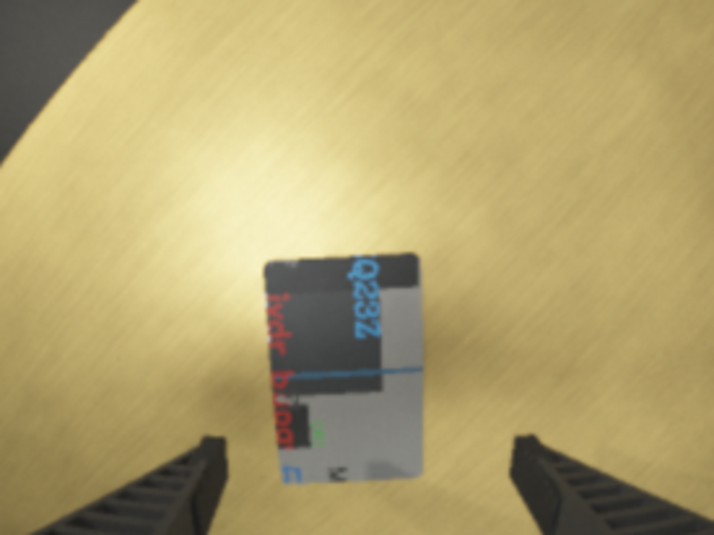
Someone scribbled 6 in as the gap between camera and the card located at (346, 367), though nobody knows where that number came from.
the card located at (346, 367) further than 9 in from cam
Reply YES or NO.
NO
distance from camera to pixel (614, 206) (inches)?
approx. 7 in
